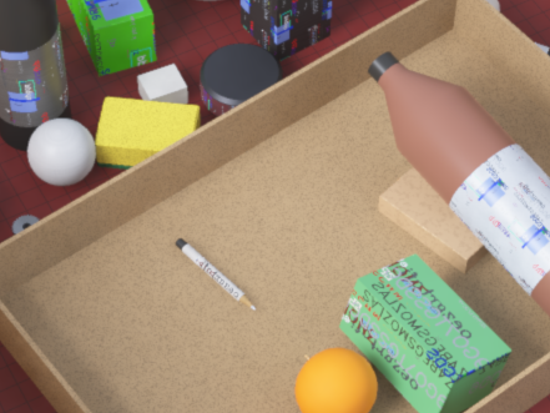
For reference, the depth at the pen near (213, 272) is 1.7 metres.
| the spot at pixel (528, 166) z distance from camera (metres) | 1.65 |
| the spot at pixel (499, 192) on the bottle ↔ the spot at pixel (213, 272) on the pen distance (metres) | 0.29 |
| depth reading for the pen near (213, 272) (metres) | 1.7 |
